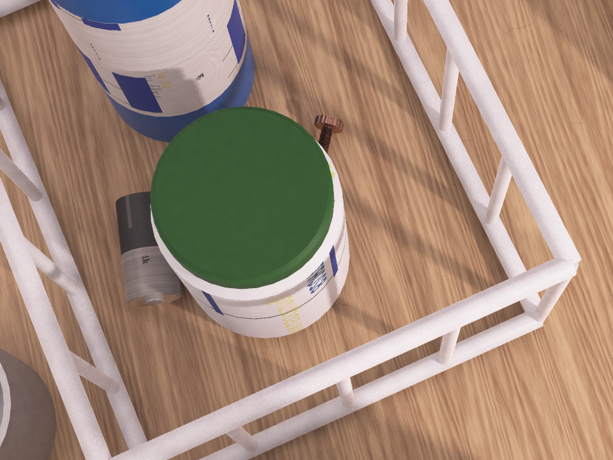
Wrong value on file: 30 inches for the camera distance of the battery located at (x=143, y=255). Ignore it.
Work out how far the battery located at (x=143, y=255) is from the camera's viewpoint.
24.2 inches
